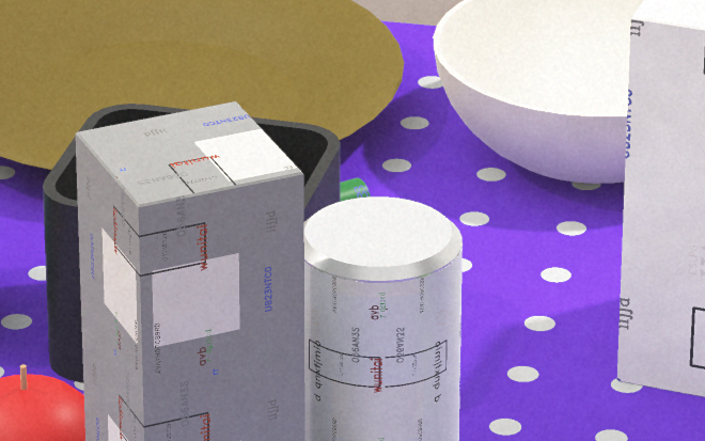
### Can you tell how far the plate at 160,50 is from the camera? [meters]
2.07m

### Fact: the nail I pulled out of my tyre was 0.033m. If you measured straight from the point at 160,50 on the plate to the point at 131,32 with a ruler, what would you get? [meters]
0.02m

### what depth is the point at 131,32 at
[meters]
2.08m

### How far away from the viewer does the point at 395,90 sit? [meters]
1.99m

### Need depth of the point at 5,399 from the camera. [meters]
1.66m

